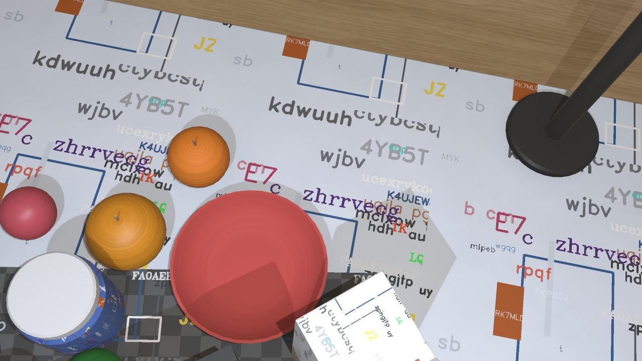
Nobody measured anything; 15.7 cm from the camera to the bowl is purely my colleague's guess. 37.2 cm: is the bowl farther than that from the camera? yes
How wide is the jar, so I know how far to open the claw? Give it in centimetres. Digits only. 7.9
